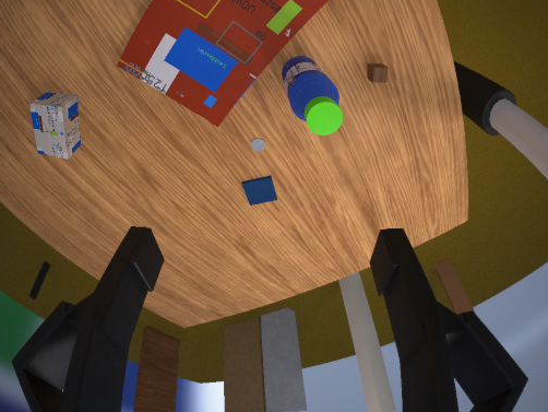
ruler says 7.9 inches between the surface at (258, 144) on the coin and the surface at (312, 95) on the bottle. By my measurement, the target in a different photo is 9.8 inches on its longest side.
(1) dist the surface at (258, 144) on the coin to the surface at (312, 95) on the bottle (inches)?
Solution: 7.9 inches
